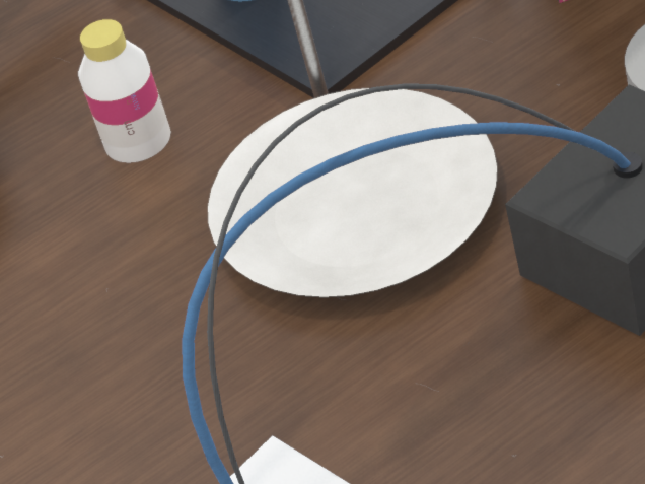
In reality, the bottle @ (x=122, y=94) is 0.05m wide.
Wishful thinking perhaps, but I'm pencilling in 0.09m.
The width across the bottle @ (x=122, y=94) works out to 0.05m.
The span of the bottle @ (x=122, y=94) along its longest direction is 0.11m.
